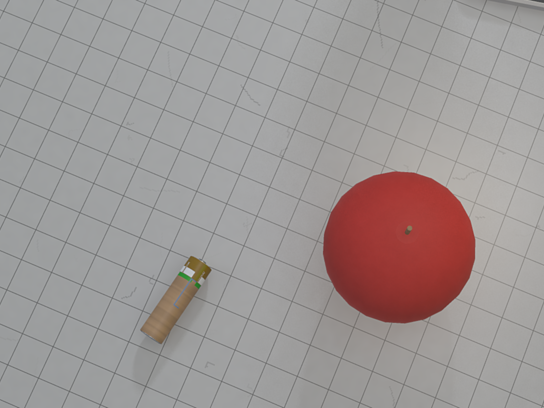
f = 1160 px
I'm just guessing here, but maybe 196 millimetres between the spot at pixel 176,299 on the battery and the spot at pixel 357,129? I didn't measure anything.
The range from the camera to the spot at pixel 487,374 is 642 millimetres.
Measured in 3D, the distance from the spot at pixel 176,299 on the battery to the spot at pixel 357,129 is 145 millimetres.
